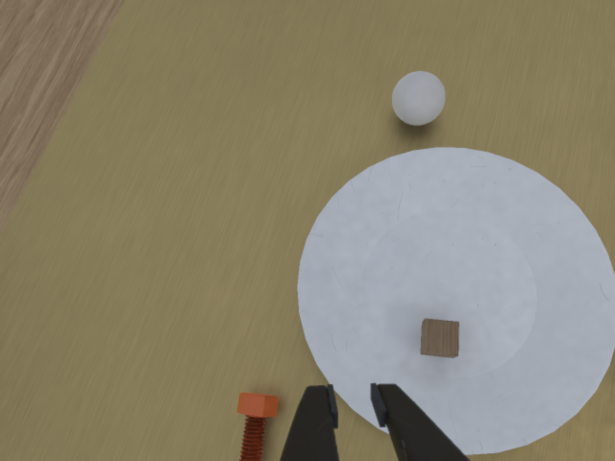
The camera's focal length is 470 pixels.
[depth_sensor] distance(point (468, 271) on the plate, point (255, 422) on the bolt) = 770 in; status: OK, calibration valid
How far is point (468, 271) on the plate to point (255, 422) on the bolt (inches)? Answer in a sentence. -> That 770 in doesn't fit this picture. I'd estimate 7.4 in.
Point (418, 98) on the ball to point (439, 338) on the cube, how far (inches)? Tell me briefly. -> About 7.2 in.
